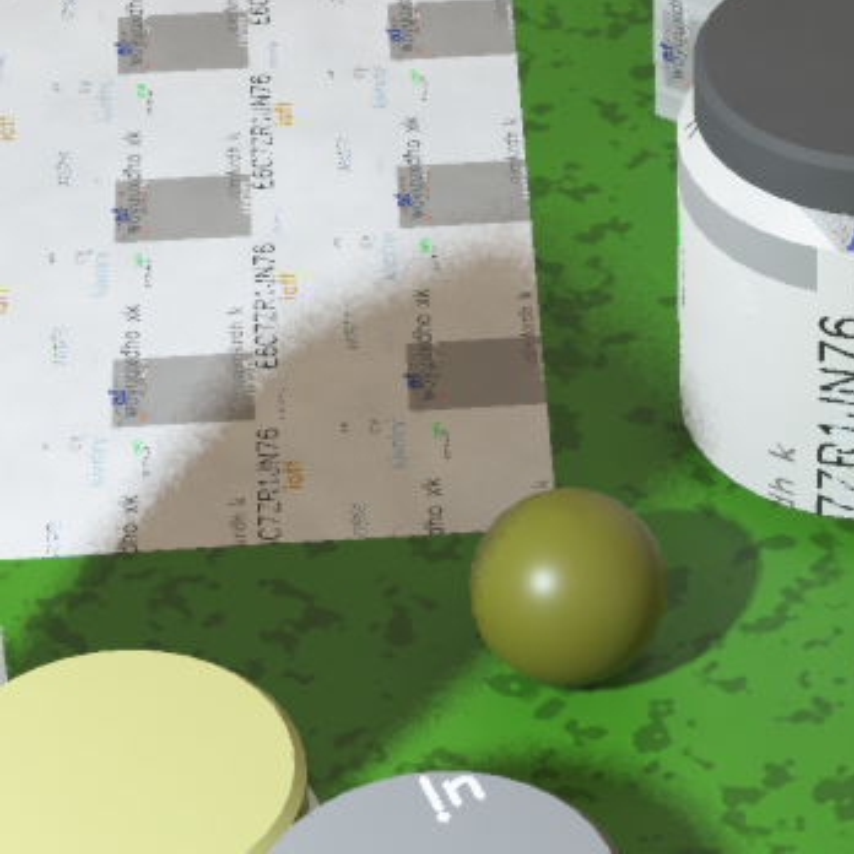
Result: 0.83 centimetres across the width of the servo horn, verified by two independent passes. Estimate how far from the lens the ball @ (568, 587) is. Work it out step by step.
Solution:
Real span: about 3.9 cm
Opposite edges: (498, 655), (637, 517)
Span in the image = sqrt((637 - 498)^2 + (655 - 517)^2) = 196 px
Focal length: about 5030 px
Depth = focal length * real span / span in the image = 5030 * 3.9 / 196 = 100.1 cm
